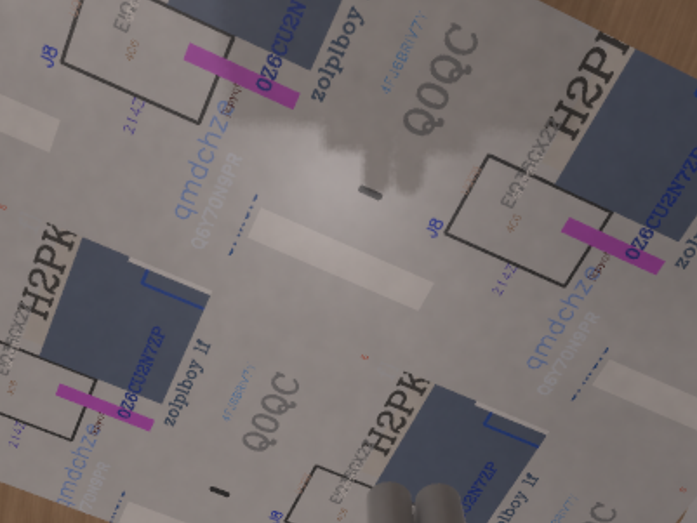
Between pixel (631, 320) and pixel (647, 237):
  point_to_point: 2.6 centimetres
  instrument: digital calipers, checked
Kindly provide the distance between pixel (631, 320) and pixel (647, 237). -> Straight line: 2.6 centimetres.
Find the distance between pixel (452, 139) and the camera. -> It's 20.4 centimetres away.
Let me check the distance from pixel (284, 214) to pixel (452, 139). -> 5 centimetres
